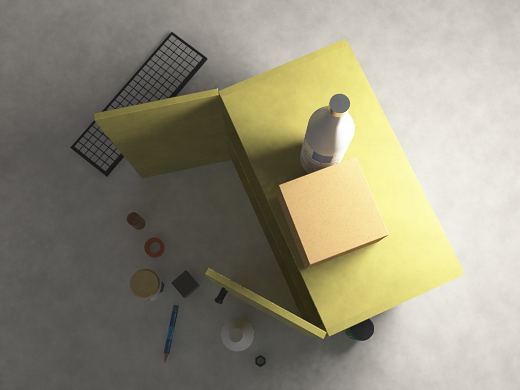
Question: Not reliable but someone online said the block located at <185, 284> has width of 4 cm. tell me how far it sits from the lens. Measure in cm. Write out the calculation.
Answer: Actual span: about 5.0 cm
Edge pixels: (178, 290), (193, 277)
Span in the image = sqrt((193 - 178)^2 + (290 - 277)^2) = 20 px
Focal length: about 630 px
Depth = focal length * actual span / span in the image = 630 * 5.0 / 20 = 157.5 cm
